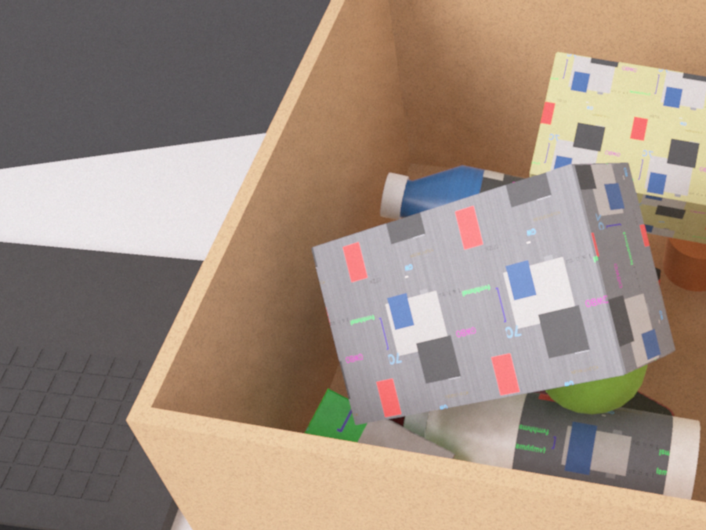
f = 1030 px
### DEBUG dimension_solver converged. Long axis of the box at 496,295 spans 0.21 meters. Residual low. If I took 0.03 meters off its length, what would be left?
That would be 0.18 meters.

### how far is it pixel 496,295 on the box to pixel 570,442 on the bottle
I get 0.157 meters.

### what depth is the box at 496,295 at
0.603 meters from the camera.

